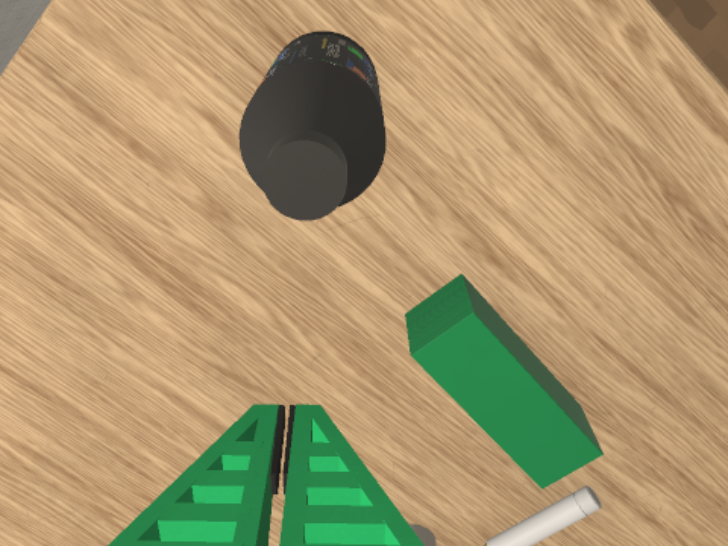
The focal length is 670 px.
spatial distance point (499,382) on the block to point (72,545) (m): 0.374
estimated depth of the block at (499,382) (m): 0.409
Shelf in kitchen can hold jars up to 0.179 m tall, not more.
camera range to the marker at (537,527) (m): 0.511
